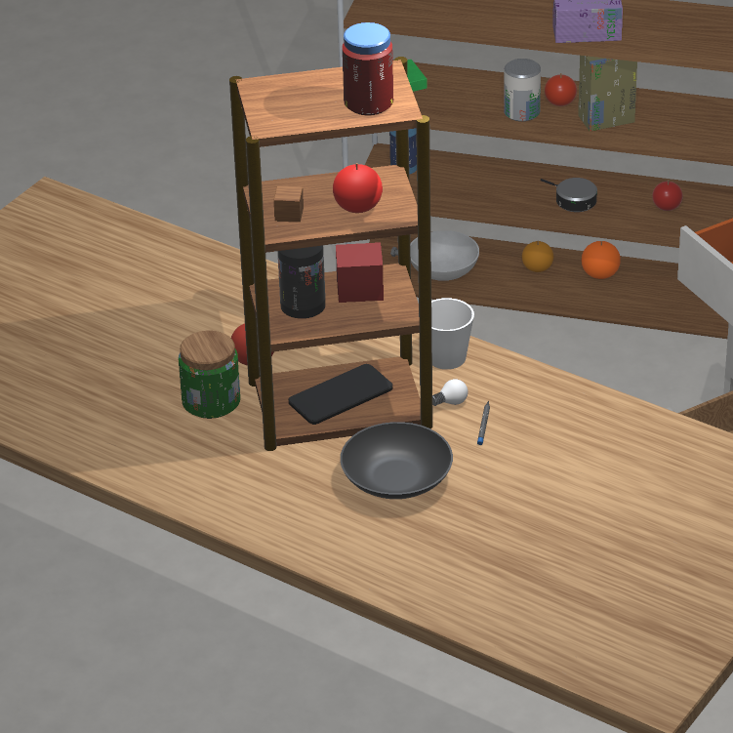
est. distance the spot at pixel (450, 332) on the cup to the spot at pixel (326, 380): 0.2 metres.
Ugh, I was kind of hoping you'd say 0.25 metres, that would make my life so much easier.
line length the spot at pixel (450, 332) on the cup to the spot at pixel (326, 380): 0.2 metres.
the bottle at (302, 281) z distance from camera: 3.89 metres.
